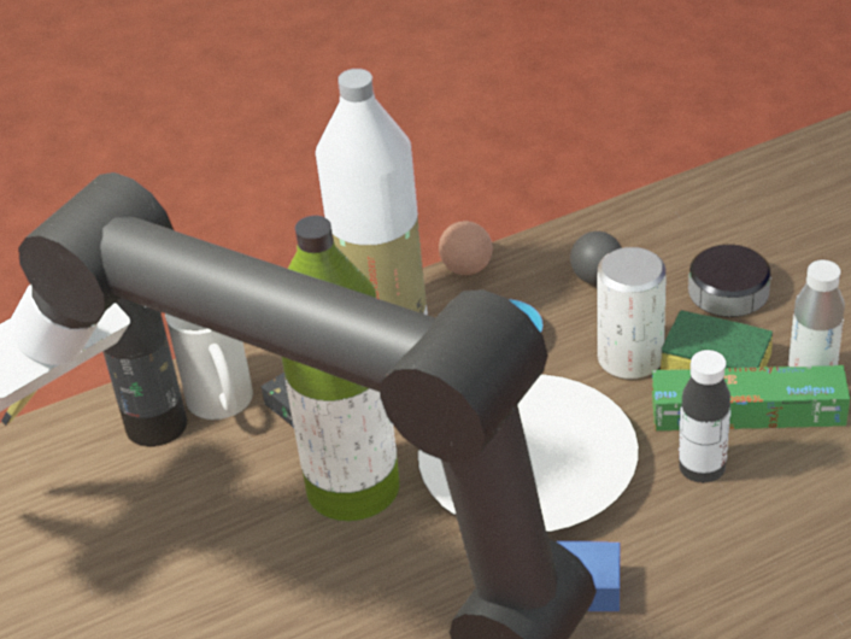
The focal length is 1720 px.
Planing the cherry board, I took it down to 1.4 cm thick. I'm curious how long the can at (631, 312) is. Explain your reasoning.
Distance ~ 169.2 cm
Endpoints: (632, 247), (632, 377)
Size in the image = 377 - 247 = 130 px
Real size = distance * size in the image / focal length = 169.2 * 130 / 1720 = 12.8 cm
